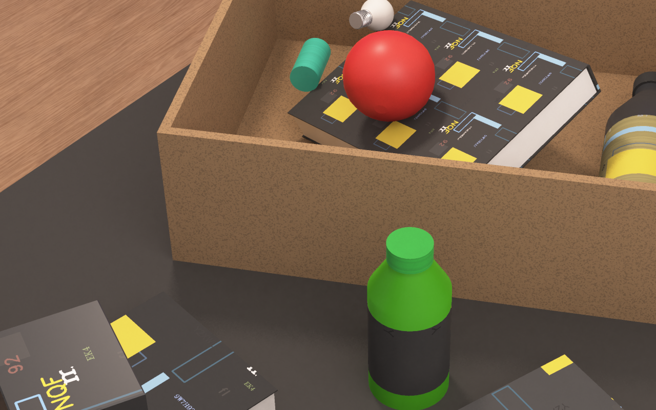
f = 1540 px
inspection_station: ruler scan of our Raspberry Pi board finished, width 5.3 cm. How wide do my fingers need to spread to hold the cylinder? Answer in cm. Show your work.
Depth ~ 123.9 cm
Opposite edges: (297, 59), (323, 70)
Span in pixels = sqrt((323 - 297)**2 + (70 - 59)**2) = 28 px
Real span = depth * span in pixels / focal length = 123.9 * 28 / 1540 = 2.3 cm
